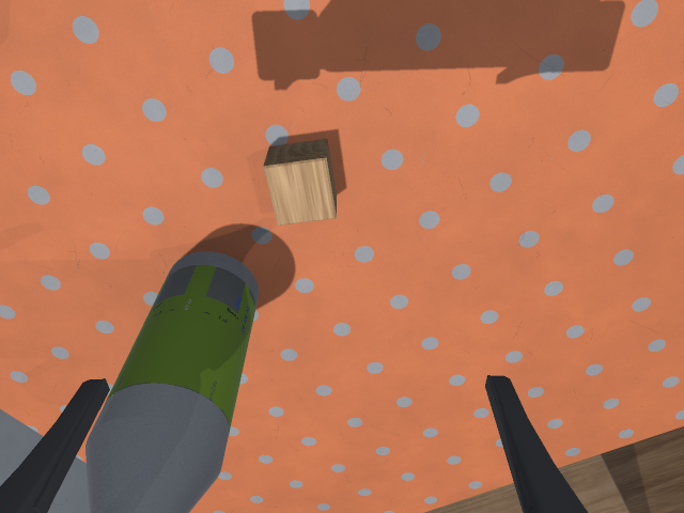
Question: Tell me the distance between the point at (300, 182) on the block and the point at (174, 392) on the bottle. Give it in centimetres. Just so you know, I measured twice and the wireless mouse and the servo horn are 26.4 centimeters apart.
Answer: The straight-line distance between the point at (300, 182) on the block and the point at (174, 392) on the bottle is 11.7 centimeters.

